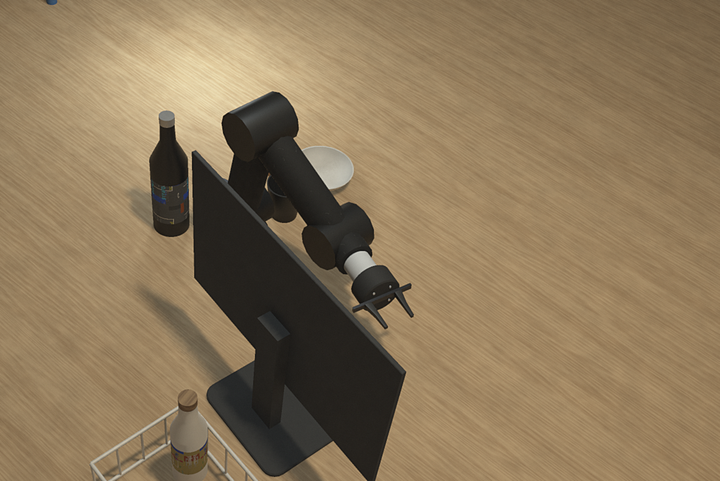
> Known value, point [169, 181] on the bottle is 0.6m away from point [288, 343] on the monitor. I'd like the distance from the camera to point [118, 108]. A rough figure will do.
2.5m.
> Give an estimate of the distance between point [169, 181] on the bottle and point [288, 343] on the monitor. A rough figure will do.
0.6m.
